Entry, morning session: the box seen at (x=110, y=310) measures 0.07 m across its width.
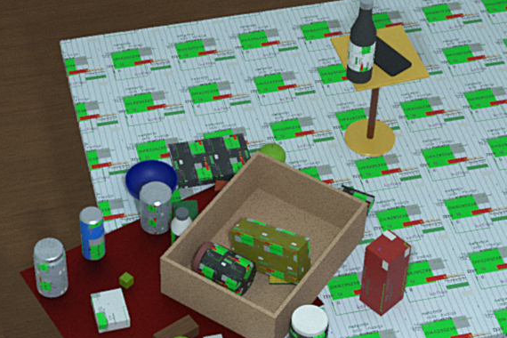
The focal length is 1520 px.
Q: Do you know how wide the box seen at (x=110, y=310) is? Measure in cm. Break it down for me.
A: Physical size = 7.0 cm (your figure)
There's nothing to calculate: the width is 7.0 cm.
